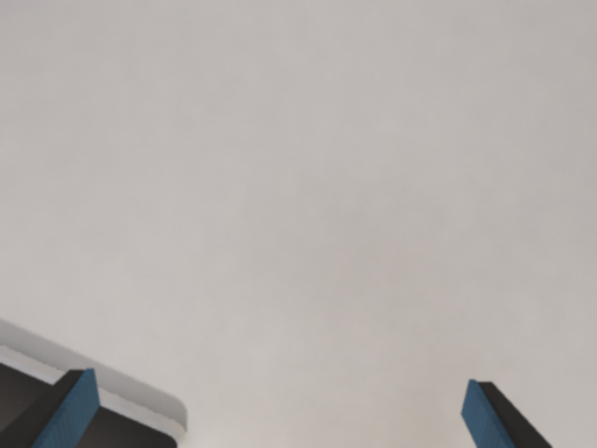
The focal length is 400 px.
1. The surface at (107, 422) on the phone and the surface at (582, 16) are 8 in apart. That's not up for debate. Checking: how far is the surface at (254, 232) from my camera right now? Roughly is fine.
5 in
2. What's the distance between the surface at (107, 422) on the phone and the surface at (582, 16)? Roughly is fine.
8 in
